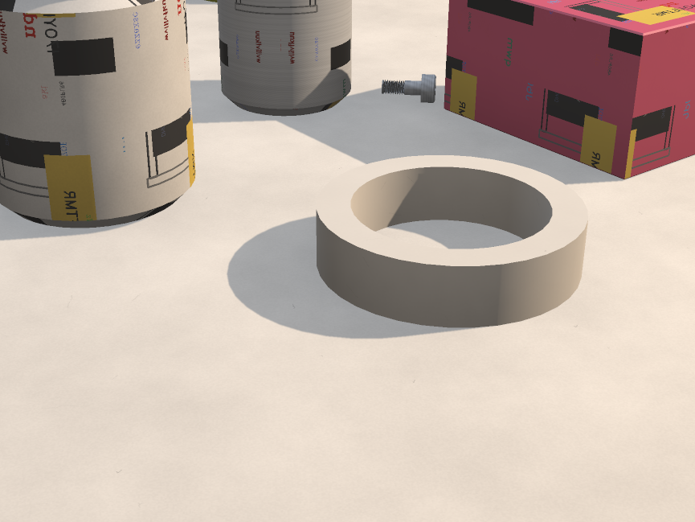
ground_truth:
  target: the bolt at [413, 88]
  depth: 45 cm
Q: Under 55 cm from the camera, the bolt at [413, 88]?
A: yes
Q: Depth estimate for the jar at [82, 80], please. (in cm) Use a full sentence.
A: Measured from the camera, the jar at [82, 80] is 32 cm away.
